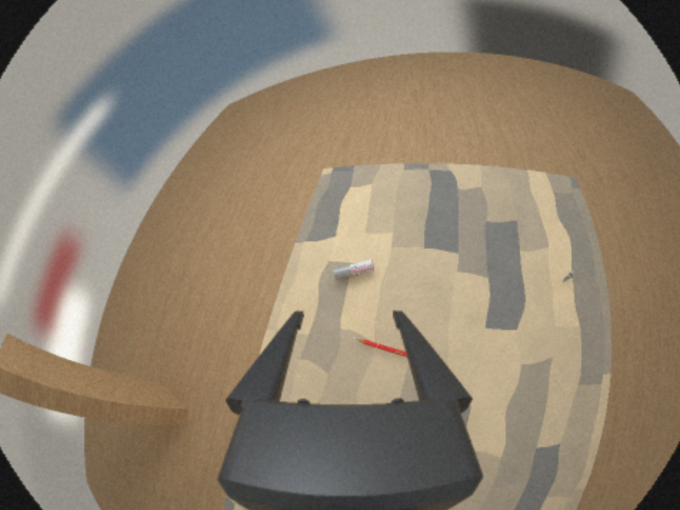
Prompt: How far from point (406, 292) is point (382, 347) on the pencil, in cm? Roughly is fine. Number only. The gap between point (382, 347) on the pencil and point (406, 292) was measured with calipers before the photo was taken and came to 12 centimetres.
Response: 12

